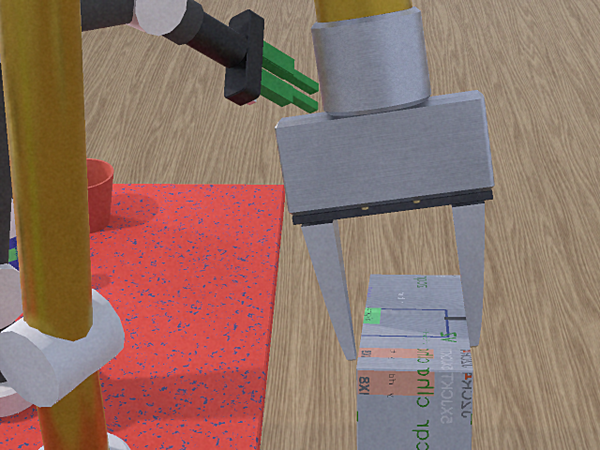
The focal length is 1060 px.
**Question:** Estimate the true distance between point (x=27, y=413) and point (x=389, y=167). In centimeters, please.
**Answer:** roughly 64.1 cm

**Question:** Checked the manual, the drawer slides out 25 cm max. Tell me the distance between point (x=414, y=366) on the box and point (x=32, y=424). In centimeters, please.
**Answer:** The distance is about 63.8 cm.

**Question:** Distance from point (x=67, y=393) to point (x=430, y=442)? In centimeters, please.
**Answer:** Looks like 42.8 cm.

